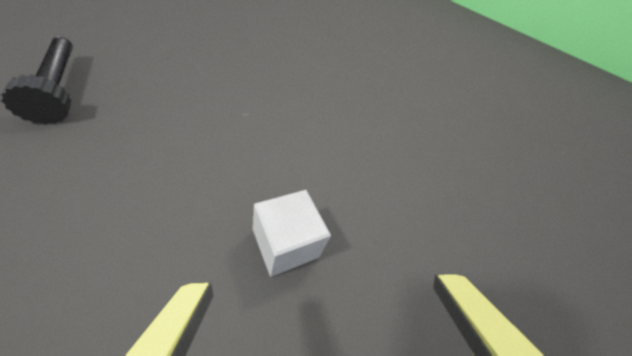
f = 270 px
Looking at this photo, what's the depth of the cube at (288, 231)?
5 inches
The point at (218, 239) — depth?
5.8 inches
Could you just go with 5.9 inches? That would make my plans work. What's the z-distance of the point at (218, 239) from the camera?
5.8 inches
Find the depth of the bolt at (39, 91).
6.2 inches
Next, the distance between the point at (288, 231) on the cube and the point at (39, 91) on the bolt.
6.7 inches
